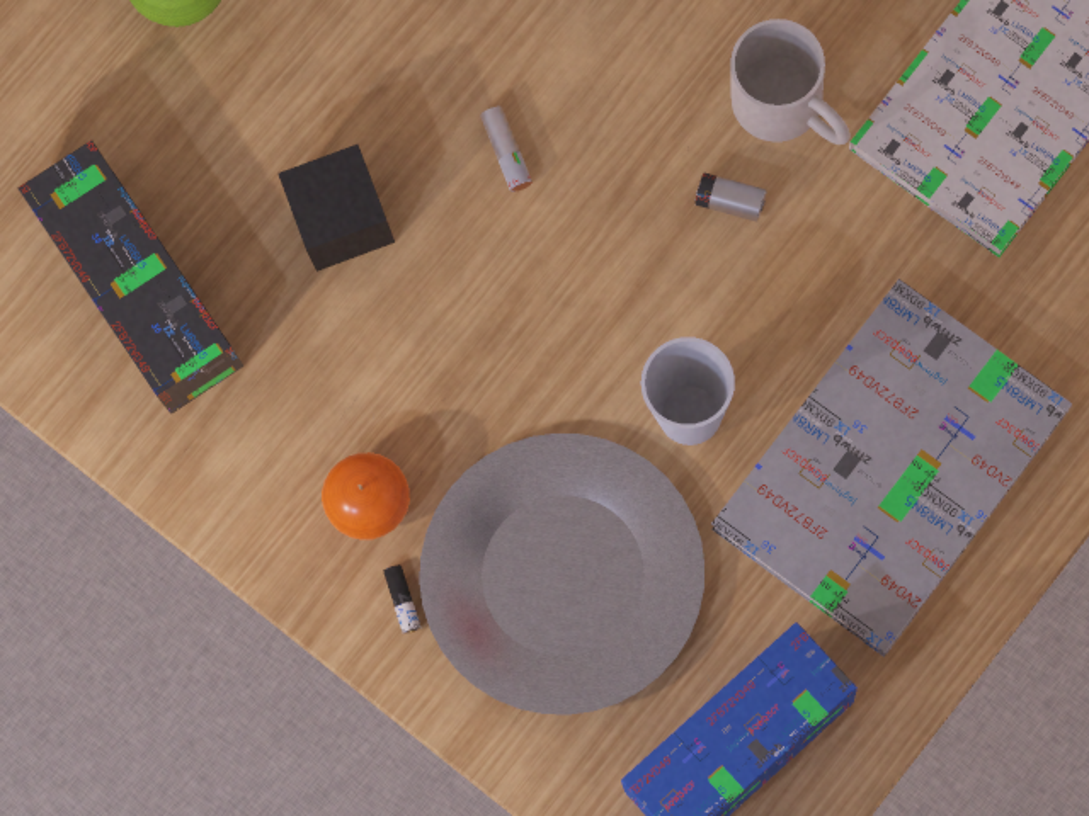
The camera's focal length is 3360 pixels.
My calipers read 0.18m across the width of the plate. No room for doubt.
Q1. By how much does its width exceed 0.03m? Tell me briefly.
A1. That would be 0.15m.

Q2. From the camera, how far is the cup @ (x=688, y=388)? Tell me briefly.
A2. Depth: 2.18m.

